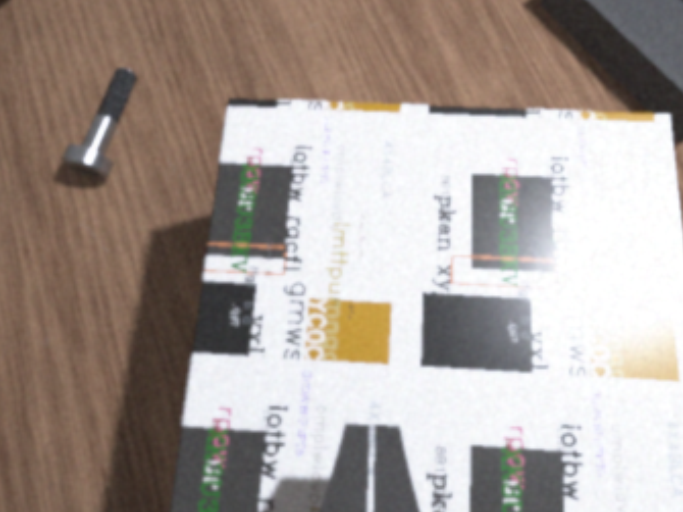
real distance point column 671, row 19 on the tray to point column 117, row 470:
13.7 inches
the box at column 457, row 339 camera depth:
7.9 inches
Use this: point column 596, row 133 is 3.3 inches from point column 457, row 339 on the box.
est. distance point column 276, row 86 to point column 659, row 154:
7.5 inches
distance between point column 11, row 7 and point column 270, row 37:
5.7 inches
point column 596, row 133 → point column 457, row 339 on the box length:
3.3 inches
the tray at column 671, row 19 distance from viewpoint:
13 inches
